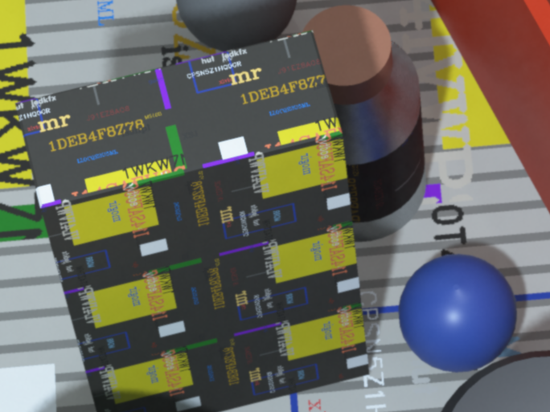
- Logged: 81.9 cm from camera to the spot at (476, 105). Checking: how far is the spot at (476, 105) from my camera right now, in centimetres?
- It's 81.9 cm away.
